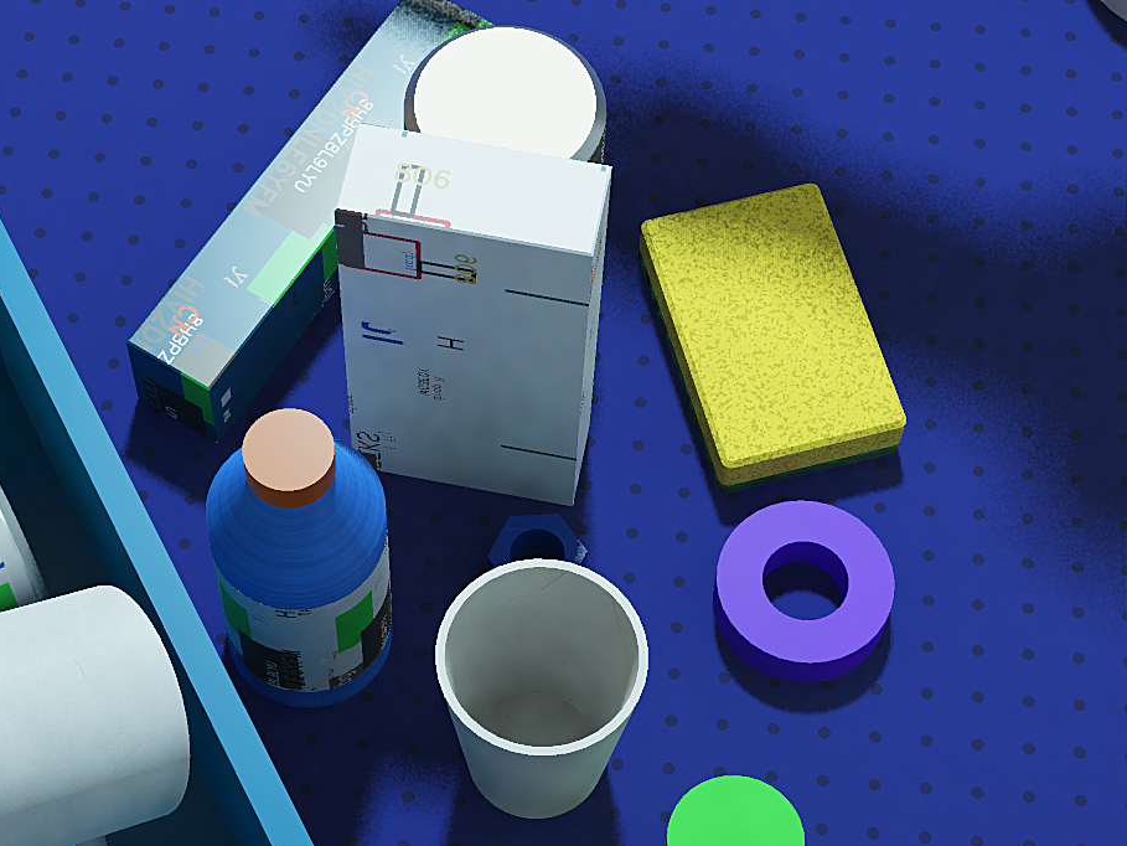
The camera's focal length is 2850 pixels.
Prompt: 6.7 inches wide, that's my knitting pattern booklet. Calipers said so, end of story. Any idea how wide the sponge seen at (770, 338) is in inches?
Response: 3 inches

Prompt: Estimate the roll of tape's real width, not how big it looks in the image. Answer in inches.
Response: 2.5 inches

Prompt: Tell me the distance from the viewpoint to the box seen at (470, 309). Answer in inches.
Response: 37.9 inches

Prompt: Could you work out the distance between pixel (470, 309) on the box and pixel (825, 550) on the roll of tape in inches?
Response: 7.2 inches

